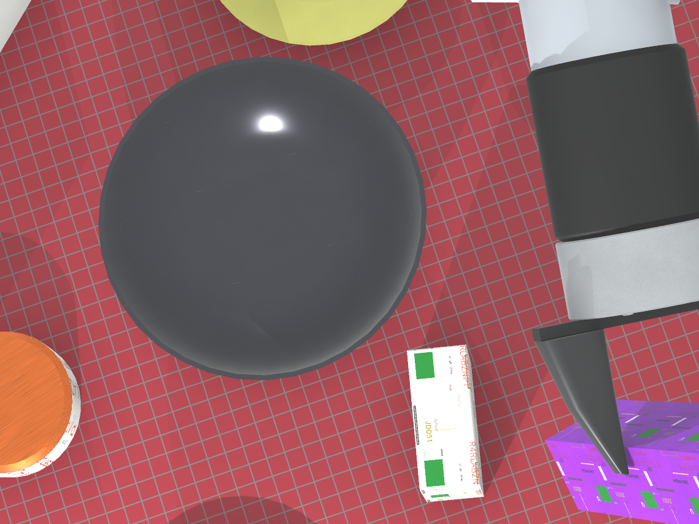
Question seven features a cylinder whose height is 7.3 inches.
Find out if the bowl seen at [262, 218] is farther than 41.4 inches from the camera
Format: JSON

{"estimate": true}

